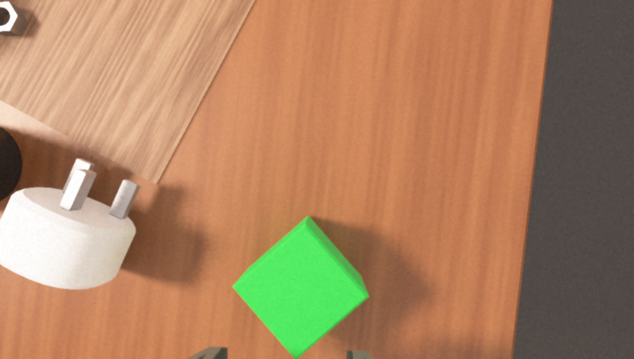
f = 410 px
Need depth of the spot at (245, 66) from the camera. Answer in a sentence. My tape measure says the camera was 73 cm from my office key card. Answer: In camera coordinates, the spot at (245, 66) has a depth of 19.1 cm.
